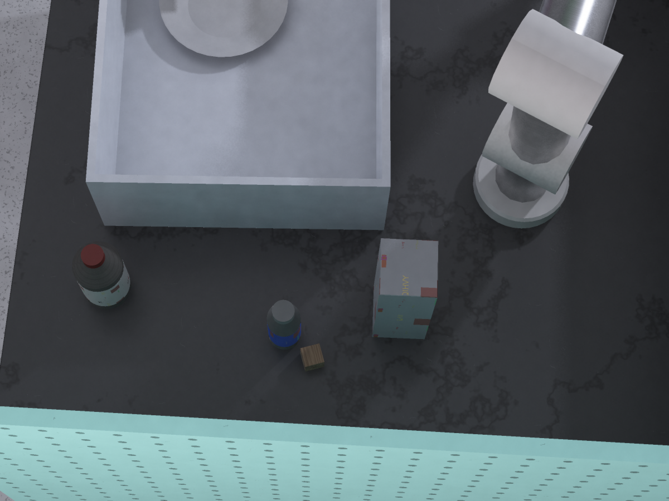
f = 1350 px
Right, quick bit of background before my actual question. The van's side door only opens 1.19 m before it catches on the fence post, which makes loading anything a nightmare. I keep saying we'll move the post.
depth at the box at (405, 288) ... 1.69 m
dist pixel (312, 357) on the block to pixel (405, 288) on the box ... 0.22 m
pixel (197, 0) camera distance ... 2.04 m
